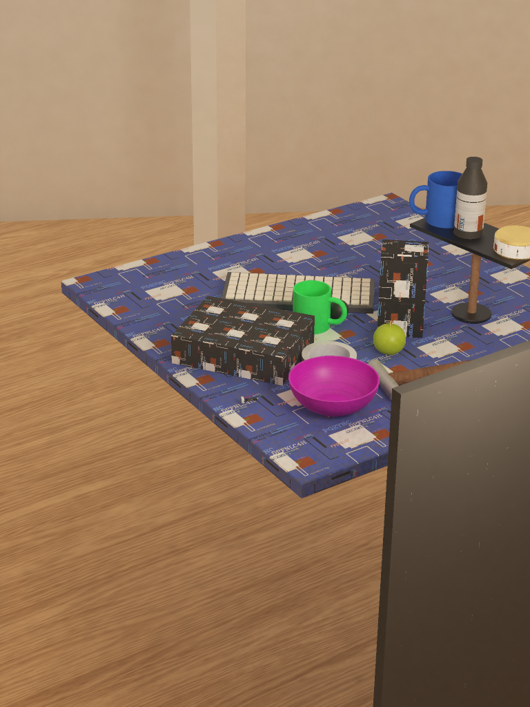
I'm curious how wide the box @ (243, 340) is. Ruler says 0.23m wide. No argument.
0.23m.

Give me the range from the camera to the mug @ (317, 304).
2.75m.

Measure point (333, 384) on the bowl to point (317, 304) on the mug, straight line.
0.22m.

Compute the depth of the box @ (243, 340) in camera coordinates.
2.64m.

